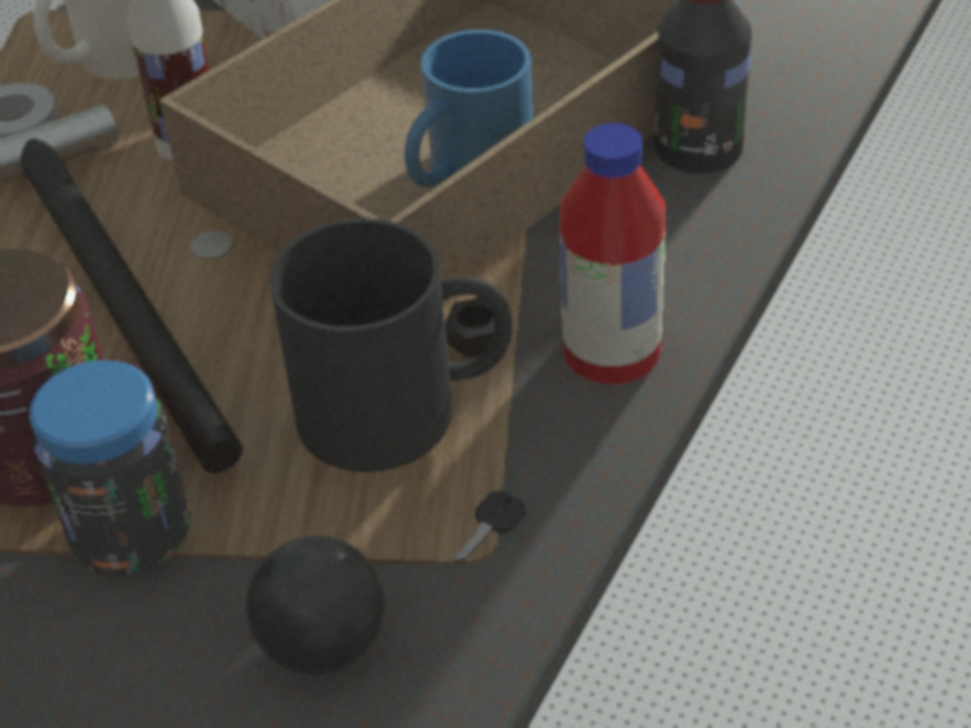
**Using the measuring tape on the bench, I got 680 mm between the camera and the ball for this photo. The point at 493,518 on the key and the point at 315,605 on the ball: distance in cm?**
12.1cm

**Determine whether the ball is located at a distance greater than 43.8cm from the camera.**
Yes

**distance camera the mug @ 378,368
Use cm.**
75.4cm

